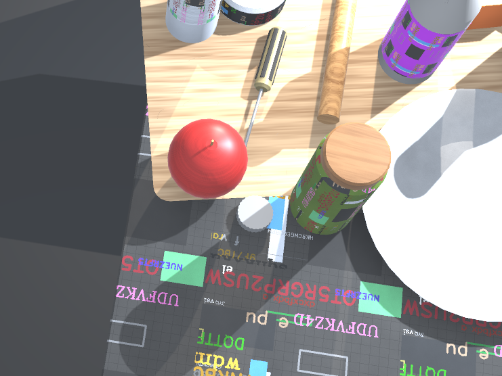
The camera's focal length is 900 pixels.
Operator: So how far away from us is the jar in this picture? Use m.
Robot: 0.823
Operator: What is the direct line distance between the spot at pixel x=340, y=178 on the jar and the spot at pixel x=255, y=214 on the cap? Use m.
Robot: 0.152
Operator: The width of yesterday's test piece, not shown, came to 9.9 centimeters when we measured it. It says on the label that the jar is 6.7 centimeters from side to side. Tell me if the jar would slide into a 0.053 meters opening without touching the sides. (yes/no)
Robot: No
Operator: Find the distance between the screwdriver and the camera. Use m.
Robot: 0.999
